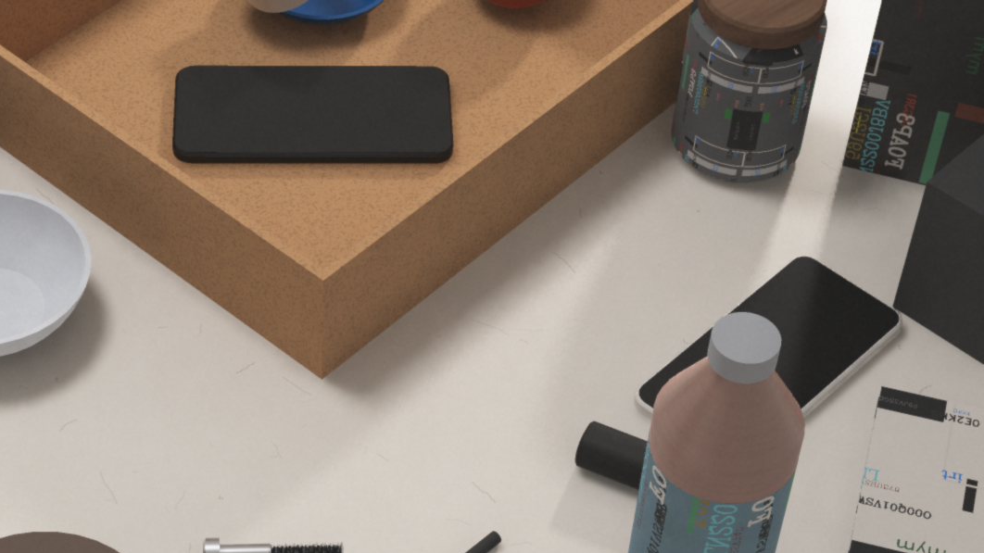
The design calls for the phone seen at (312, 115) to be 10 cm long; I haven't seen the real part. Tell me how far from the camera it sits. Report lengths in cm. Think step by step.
True size ≈ 15.8 cm
Edge pixels: (173, 114), (450, 114)
Size in the image = 450 - 173 = 277 px
Focal length ≈ 2390 px
Depth = focal length · true size / size in the image = 2390 · 15.8 / 277 = 136.3 cm
